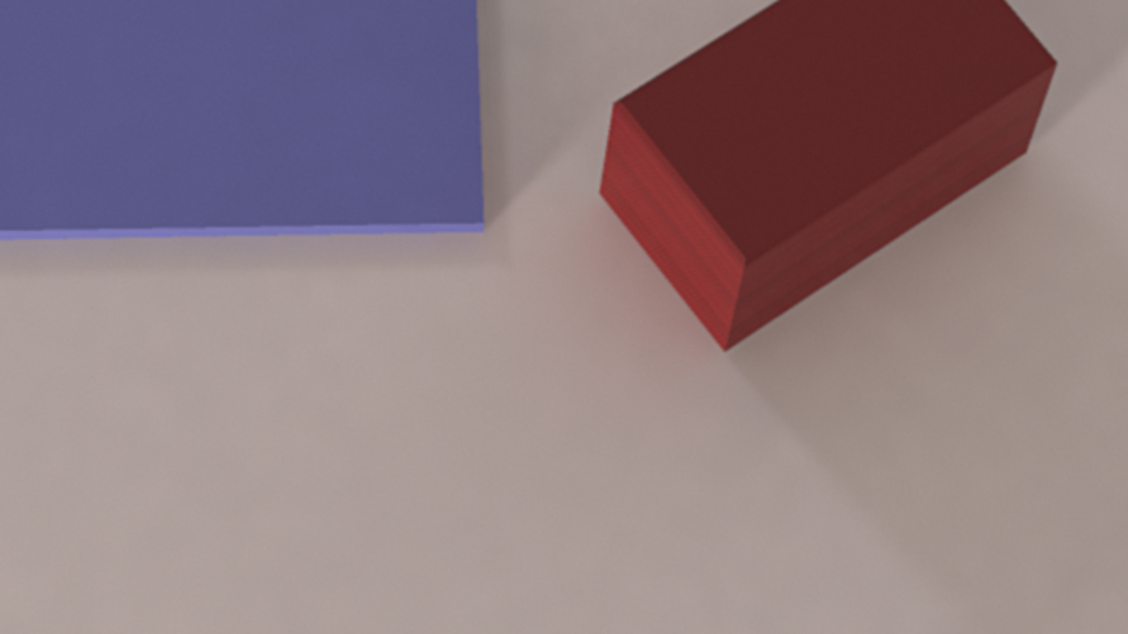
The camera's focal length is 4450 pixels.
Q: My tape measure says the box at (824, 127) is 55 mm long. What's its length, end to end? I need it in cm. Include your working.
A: Actual span = 5.5 cm (from the question)
There's nothing to calculate: the length is 5.5 cm.
